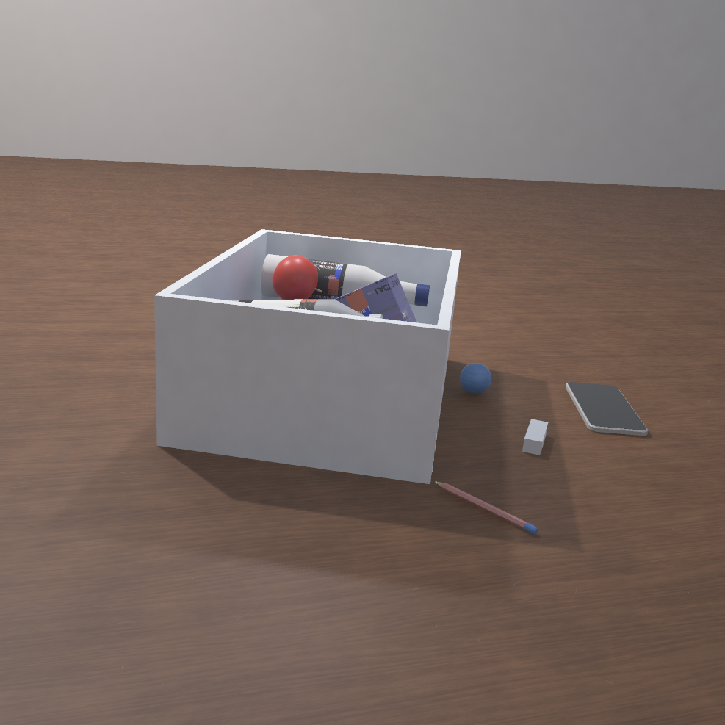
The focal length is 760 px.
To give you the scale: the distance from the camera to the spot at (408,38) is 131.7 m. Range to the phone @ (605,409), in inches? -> About 39.8 inches from the camera.
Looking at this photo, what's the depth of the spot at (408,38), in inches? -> I think there's been a mix-up: it looks like 131.7 inches, not 131.7 m.
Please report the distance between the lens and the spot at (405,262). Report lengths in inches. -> I'd estimate 44.1 inches.
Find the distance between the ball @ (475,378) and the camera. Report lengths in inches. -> The depth is 40.3 inches.
